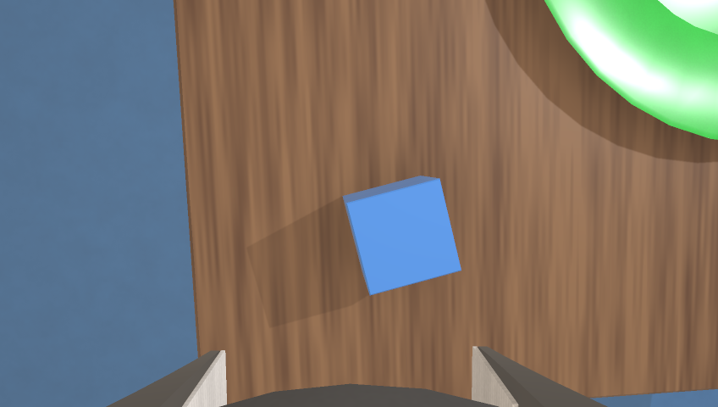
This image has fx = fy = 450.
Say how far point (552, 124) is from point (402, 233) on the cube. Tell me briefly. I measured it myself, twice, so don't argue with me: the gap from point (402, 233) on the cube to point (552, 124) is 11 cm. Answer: I get 11 cm.
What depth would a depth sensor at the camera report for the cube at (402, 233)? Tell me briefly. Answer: That's 19.8 cm.
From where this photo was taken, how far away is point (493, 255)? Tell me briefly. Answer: The camera is 24.6 cm from point (493, 255).
